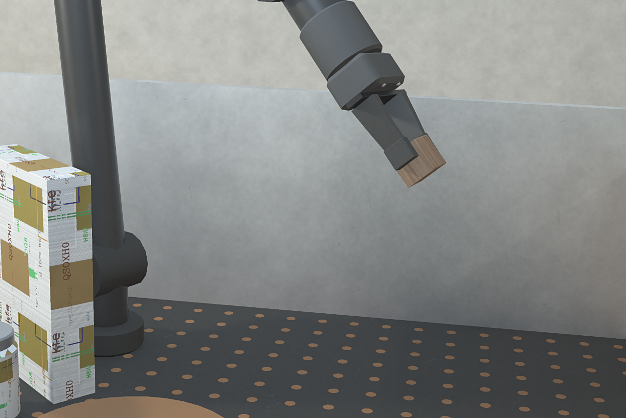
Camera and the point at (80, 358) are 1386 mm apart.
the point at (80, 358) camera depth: 1386 mm.
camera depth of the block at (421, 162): 1152 mm.
